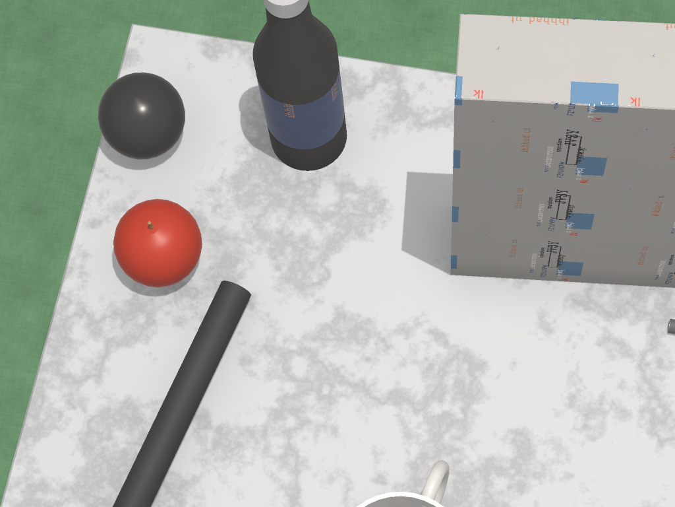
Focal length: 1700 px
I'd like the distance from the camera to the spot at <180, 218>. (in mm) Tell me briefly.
Roughly 1253 mm.

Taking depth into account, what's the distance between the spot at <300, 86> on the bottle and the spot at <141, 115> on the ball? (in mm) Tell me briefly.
Around 149 mm, point to point.

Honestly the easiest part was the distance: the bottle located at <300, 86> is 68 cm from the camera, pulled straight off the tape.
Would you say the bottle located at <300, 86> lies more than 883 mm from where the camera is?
no

